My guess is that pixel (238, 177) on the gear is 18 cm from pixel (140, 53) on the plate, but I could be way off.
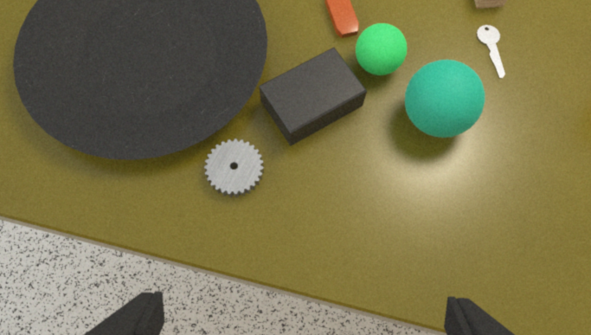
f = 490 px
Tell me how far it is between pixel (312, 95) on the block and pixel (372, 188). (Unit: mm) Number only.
81
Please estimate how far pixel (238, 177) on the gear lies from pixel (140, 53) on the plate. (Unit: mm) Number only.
136
